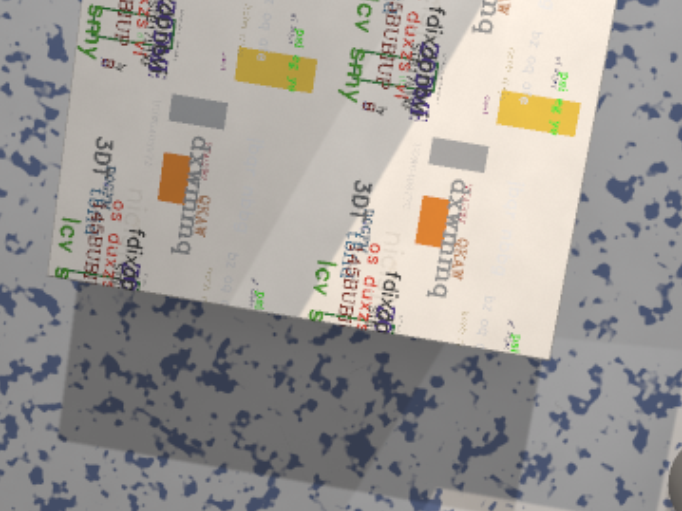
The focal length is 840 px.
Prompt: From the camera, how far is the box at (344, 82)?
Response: approx. 14 inches

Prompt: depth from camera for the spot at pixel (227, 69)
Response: approx. 14.1 inches

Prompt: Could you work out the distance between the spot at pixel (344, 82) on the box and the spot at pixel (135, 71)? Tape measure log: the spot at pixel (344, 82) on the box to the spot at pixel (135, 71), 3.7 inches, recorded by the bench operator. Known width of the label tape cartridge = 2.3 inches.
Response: 3.7 inches

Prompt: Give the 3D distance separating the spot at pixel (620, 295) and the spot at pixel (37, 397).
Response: approx. 13.4 inches

